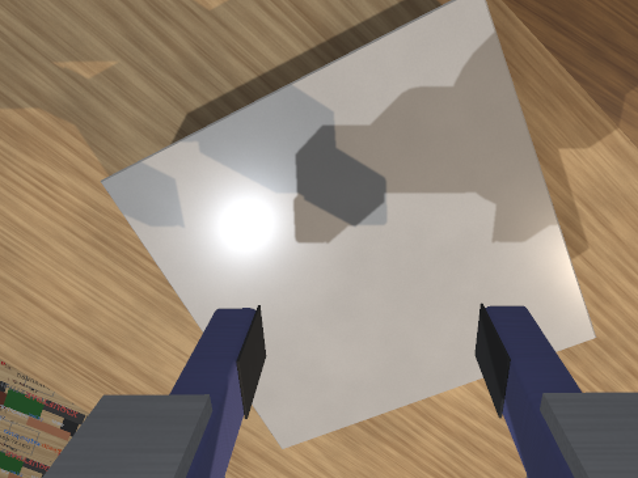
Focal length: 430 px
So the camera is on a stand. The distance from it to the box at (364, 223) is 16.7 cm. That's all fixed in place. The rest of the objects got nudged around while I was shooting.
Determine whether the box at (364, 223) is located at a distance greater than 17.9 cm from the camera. No
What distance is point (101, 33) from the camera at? 20.8 cm
